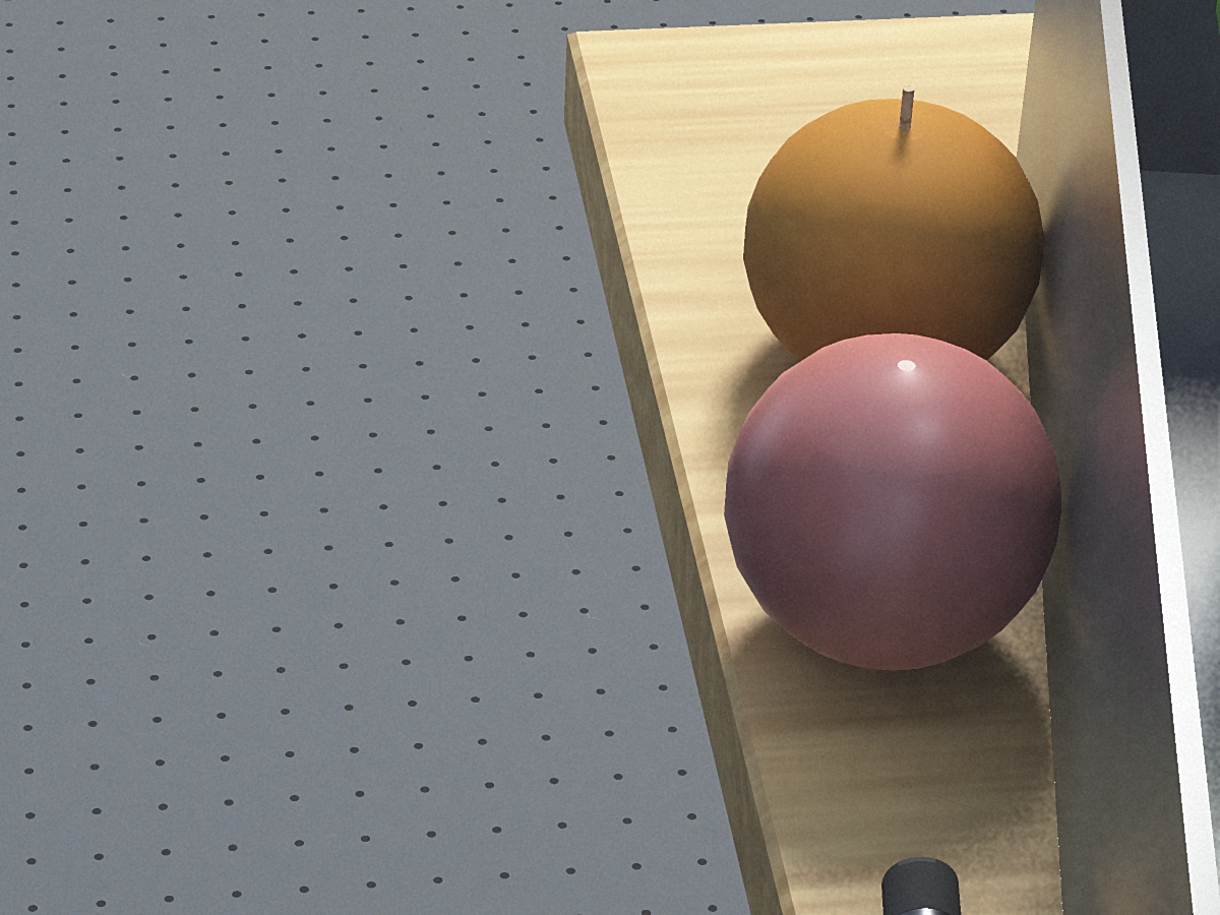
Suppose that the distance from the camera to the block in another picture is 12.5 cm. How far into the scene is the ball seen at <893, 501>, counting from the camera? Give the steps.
True size: about 6.5 cm
Edge pixels: (725, 501), (1060, 501)
Size in pixels = 1060 - 725 = 335 px
Focal length: about 3810 px
Depth = focal length * true size / size in pixels = 3810 * 6.5 / 335 = 73.9 cm
